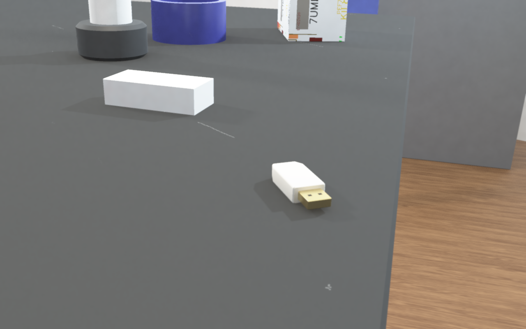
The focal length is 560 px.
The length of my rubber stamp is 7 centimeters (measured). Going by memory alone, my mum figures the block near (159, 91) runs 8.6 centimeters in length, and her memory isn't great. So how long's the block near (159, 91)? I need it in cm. 8.1 centimeters
